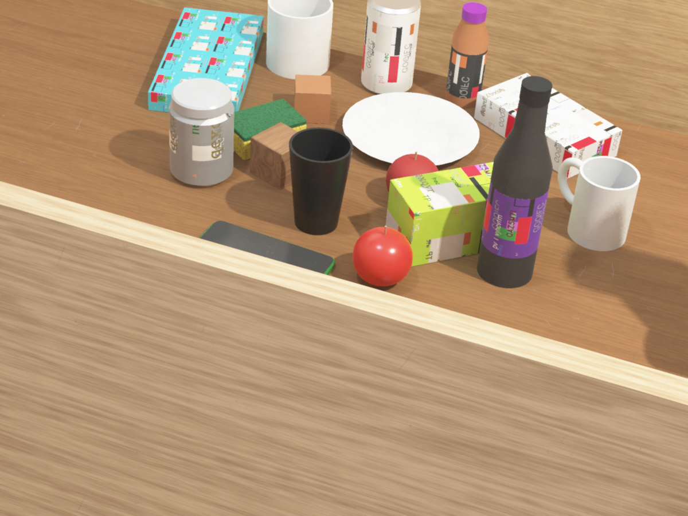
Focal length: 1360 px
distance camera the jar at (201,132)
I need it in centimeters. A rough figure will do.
150 cm.
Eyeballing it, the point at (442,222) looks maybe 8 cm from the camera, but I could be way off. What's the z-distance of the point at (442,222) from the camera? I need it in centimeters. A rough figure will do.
143 cm.
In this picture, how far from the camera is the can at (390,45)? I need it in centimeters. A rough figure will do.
168 cm.
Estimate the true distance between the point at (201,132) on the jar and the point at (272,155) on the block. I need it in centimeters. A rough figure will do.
9 cm.
